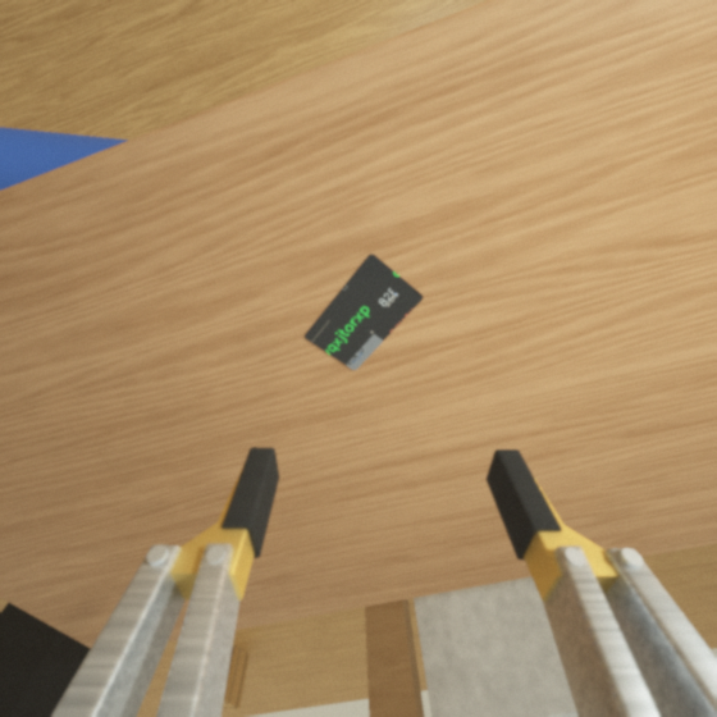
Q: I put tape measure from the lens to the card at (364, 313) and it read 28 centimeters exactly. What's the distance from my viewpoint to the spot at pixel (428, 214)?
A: 24 centimeters
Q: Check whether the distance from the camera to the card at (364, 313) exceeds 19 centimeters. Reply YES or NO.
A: YES
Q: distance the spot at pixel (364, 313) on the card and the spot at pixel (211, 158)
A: 15 centimeters
